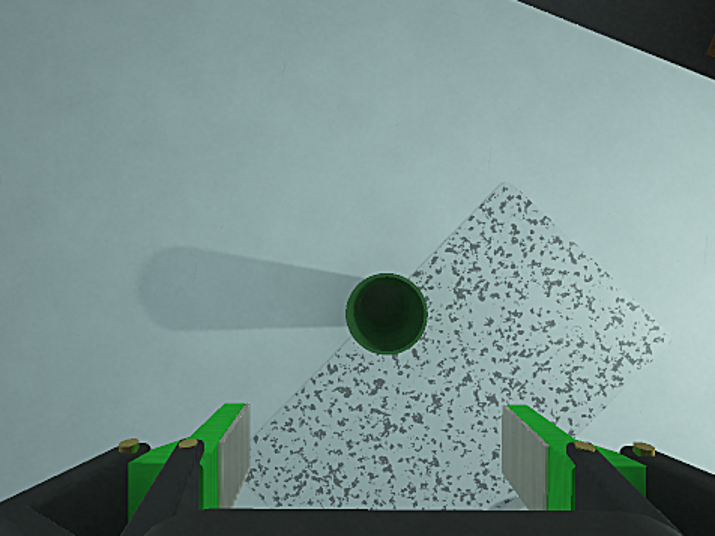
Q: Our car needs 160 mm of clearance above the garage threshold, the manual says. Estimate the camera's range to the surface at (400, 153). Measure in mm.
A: Somewhere near 417 mm.
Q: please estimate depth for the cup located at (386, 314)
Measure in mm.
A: It's 412 mm away.
